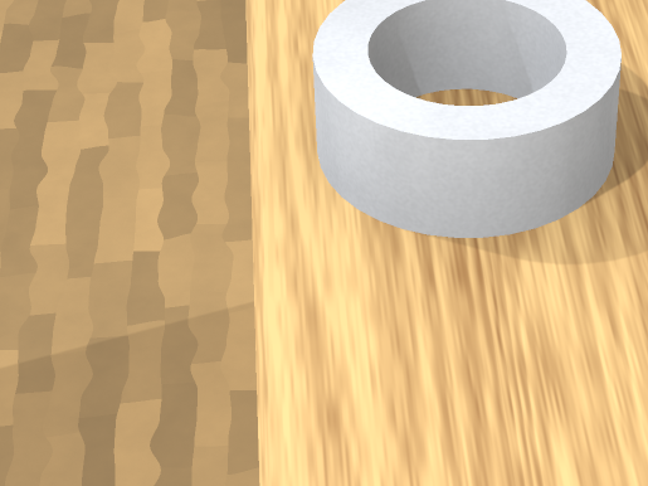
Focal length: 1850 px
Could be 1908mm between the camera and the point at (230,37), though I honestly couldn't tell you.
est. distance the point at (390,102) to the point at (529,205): 27mm
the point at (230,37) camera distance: 2045mm
